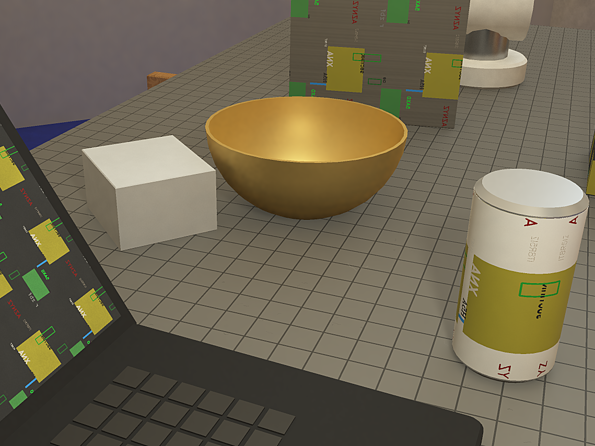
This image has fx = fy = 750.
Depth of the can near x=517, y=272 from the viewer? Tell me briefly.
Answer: 17.3 in or so.
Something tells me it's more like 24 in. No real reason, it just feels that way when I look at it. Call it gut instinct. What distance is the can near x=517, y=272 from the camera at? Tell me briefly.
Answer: About 17.3 in from the camera.
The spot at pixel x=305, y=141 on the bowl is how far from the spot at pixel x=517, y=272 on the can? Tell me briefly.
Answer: Just about 14.5 in.
